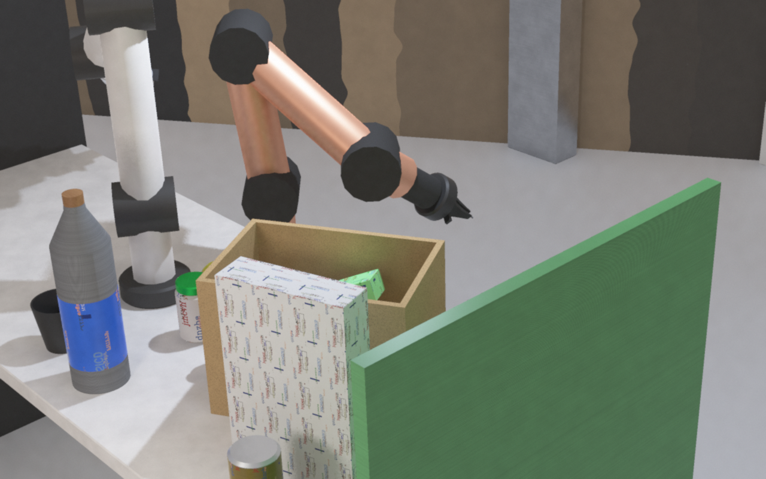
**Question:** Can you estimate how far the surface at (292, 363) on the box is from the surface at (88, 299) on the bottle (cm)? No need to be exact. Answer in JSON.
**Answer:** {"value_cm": 40}

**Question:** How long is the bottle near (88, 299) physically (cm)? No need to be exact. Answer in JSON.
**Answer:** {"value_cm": 32}

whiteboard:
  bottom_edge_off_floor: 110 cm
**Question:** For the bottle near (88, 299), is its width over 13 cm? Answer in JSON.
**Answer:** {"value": false}

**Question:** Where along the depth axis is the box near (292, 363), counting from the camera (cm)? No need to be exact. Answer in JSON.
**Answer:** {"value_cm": 158}

